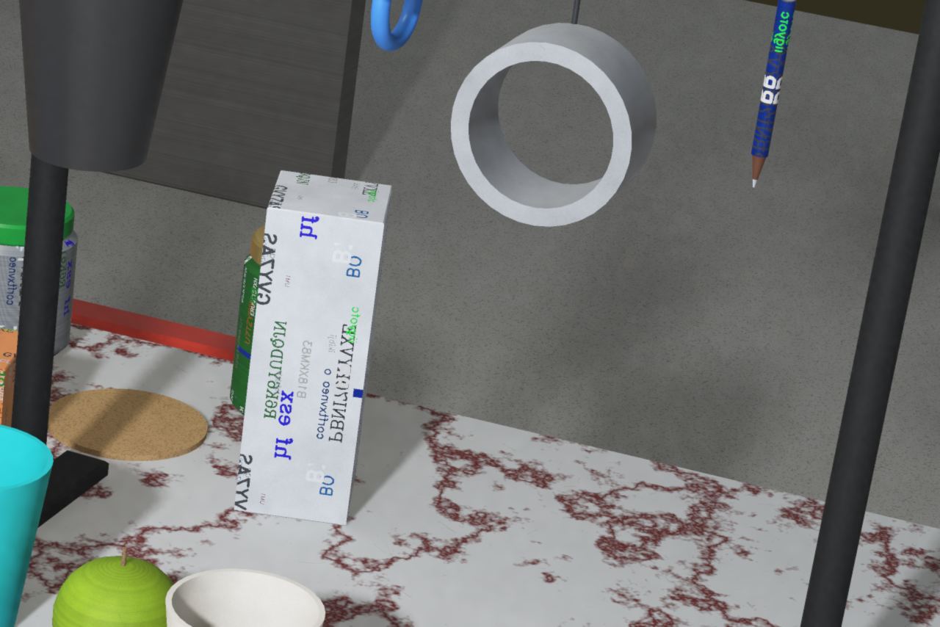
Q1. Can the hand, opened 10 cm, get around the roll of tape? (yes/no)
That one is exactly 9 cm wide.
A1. Yes.

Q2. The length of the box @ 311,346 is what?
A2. 18 cm.

